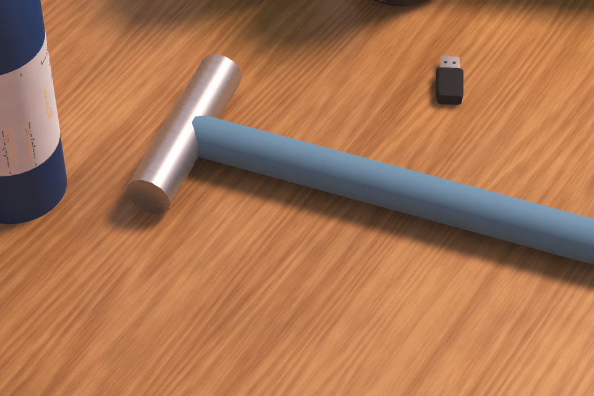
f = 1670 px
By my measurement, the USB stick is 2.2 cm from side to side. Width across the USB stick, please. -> 2.2 cm
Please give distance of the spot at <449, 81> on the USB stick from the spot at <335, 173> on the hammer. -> 15.3 cm
